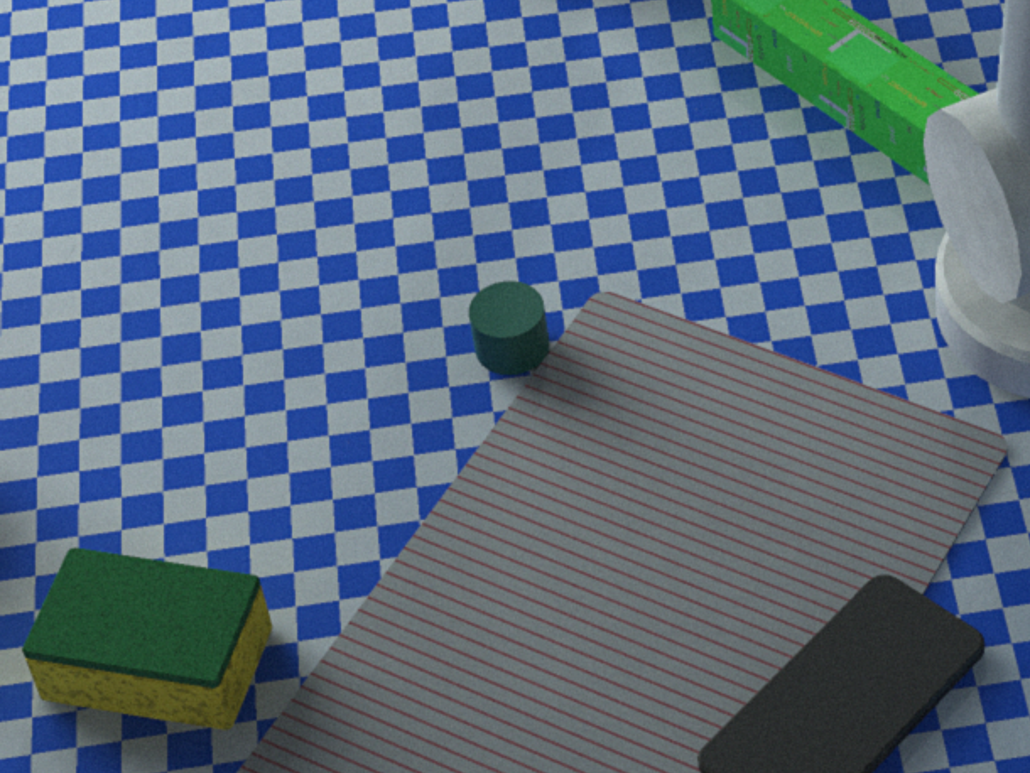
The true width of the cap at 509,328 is 4 cm.
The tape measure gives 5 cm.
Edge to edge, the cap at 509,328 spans 5 cm.
